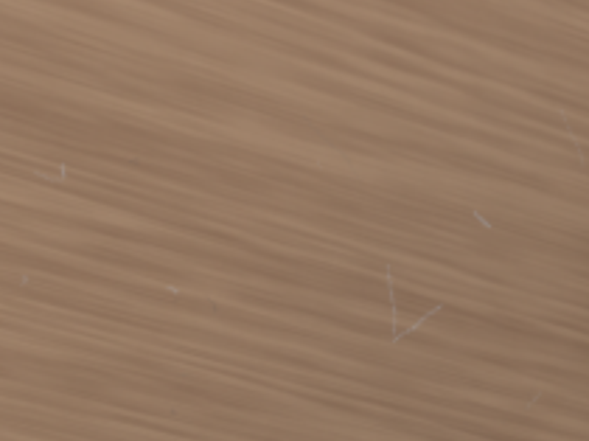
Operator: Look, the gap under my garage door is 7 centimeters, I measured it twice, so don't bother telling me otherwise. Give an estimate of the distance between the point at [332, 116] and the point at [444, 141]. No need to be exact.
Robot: 2 centimeters
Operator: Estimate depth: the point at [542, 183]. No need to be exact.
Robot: Around 18 centimeters.
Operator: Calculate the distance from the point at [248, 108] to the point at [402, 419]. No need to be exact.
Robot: My estimate is 8 centimeters.
